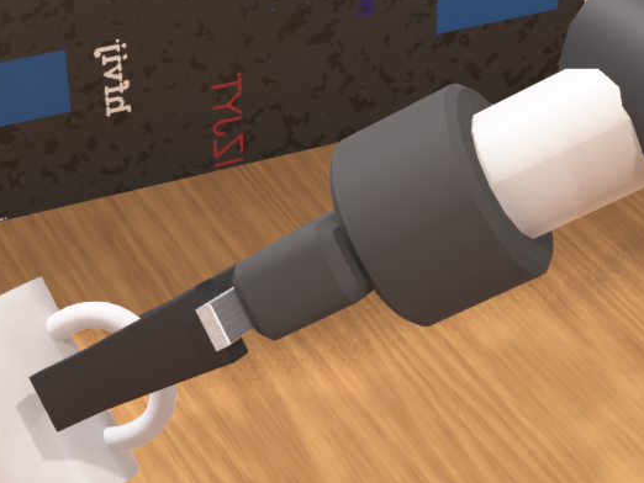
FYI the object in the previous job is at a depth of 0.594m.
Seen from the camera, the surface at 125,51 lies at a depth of 0.95m.
